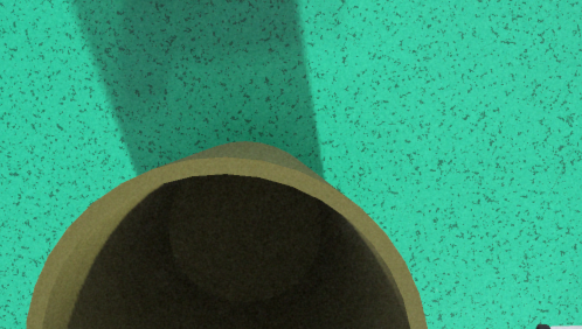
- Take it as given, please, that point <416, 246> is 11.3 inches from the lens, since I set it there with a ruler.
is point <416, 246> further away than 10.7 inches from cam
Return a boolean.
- True
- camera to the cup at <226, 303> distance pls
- Around 11.1 inches.
